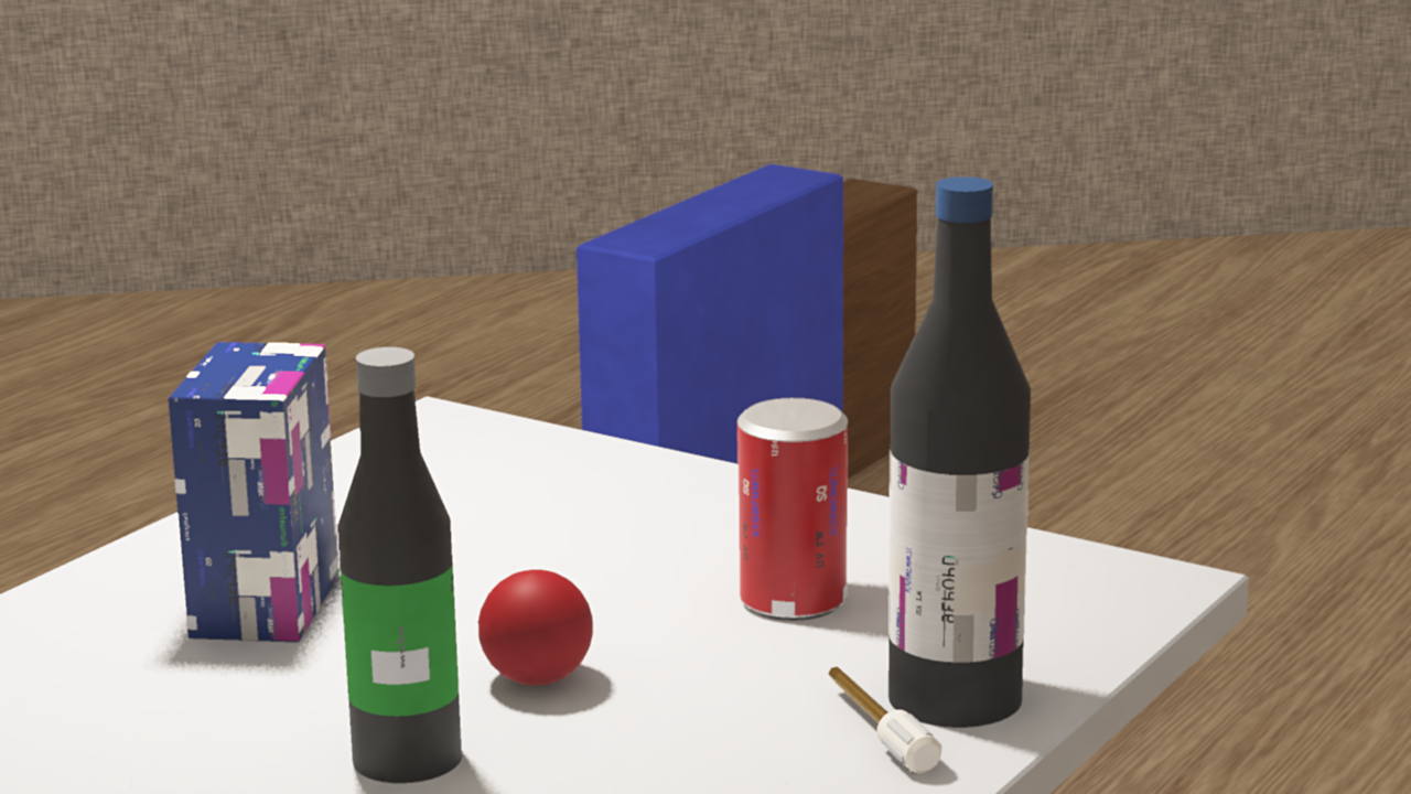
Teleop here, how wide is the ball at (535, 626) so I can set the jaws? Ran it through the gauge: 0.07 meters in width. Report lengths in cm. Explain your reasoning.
Actual span = 7.0 cm, as given
No estimate is needed, so the answer is 7.0 cm.
